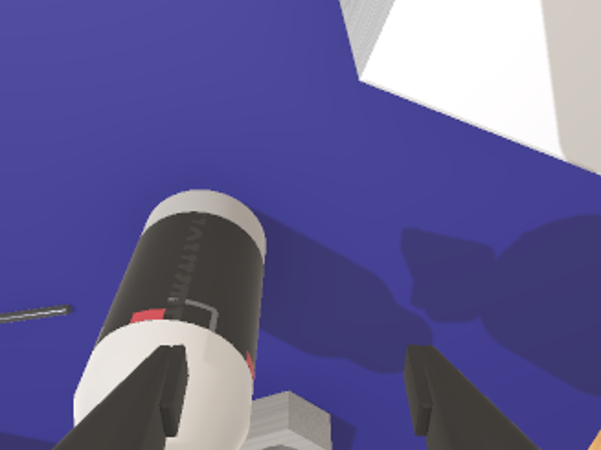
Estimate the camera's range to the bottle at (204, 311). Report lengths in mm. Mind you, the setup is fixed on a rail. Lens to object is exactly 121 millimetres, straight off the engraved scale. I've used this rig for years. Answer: Along the camera's viewing axis, the bottle at (204, 311) is 121 millimetres out.
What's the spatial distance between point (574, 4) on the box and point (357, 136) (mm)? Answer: Measured point to point, point (574, 4) on the box and point (357, 136) are 76 millimetres apart.
